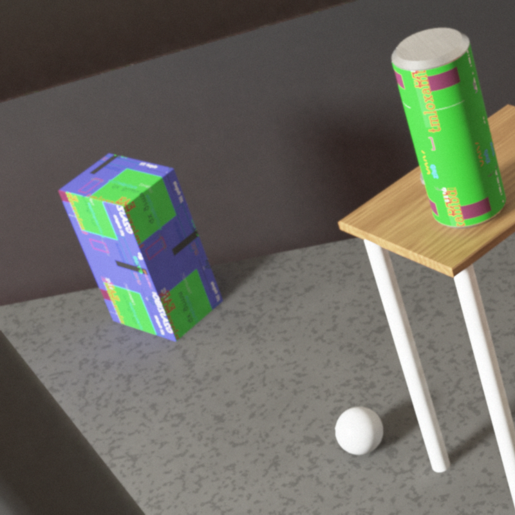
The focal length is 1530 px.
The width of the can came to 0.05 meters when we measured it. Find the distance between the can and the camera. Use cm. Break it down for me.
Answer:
Real size ≈ 5.0 cm, as given
Edge pixels: (412, 137), (487, 119)
Size in pixels = √((487 - 412)² + (137 - 119)²) = 77 px
Distance from the camera = focal length × real size / size in pixels = 1530 × 5.0 / 77 = 99.4 cm
